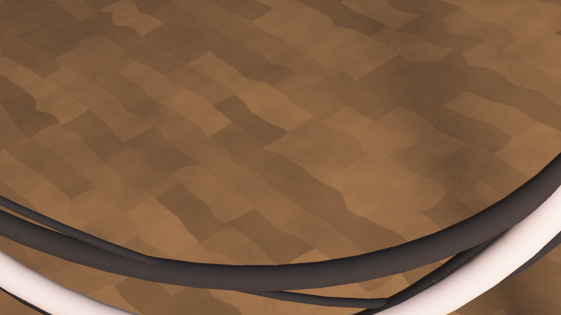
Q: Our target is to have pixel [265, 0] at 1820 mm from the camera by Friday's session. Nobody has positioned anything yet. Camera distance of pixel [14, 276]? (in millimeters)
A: 518 mm
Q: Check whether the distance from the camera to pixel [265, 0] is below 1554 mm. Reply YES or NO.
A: YES
